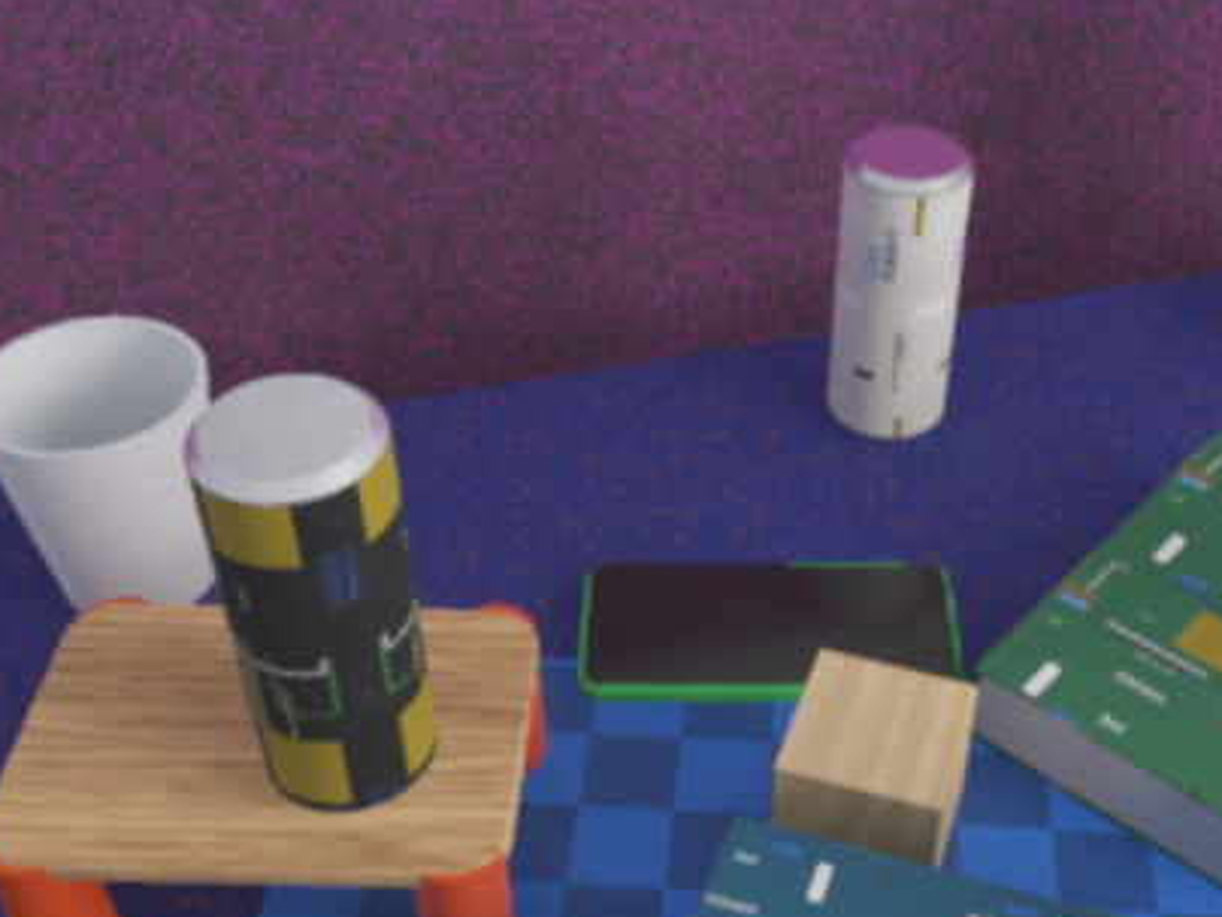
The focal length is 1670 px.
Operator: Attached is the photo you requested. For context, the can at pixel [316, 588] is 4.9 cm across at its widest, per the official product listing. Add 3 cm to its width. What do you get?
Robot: 7.9 cm.
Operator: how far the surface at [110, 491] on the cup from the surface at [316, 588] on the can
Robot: About 19.9 cm.
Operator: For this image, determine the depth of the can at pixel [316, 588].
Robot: About 44.4 cm.
